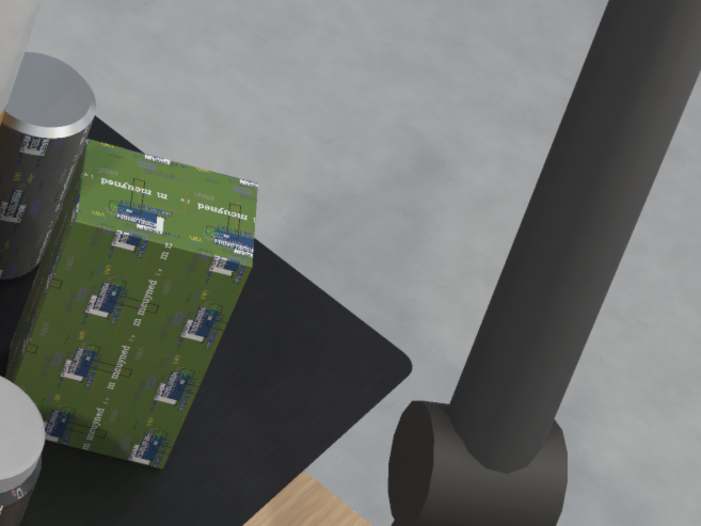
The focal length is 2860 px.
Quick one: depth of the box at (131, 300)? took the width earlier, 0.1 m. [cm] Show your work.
Actual size ≈ 10.0 cm, as given
Endpoints: (37, 269), (220, 337)
Size in pixels = √((220 - 37)² + (337 - 269)²) = 195 px
Depth = focal length × actual size / size in pixels = 2860 × 10.0 / 195 = 146.7 cm
